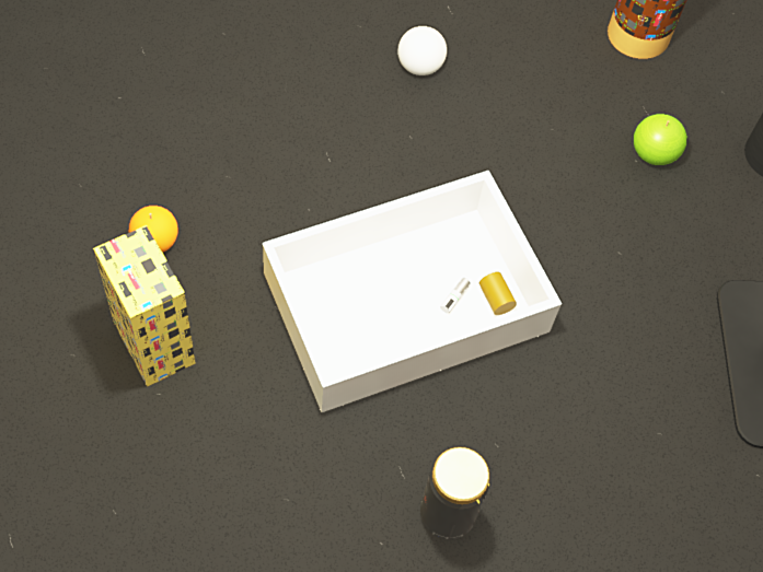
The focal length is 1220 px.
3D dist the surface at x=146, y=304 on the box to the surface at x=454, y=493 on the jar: 1.2 feet
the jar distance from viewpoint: 4.1 feet
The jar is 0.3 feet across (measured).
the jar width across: 0.3 feet
